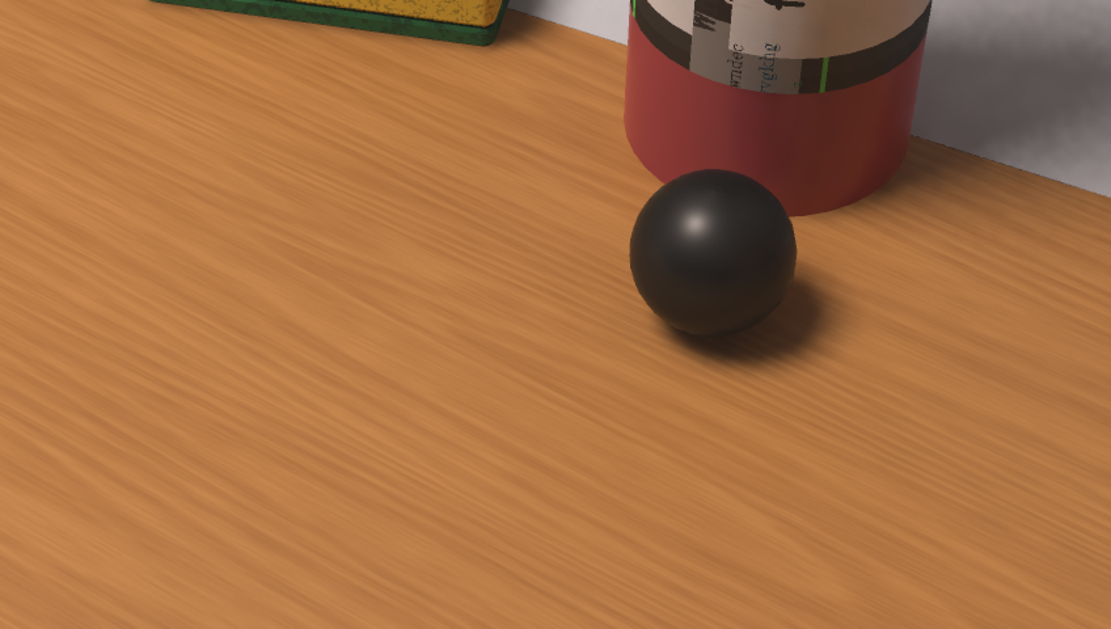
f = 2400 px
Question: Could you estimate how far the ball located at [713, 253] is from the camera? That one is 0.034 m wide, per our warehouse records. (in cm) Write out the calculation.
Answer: Real size = 3.4 cm (your figure)
Edge pixels: (653, 311), (771, 194)
Size in the image = sqrt((771 - 653)^2 + (311 - 194)^2) = 166 px
Distance = focal length * real size / size in the image = 2400 * 3.4 / 166 = 49.2 cm
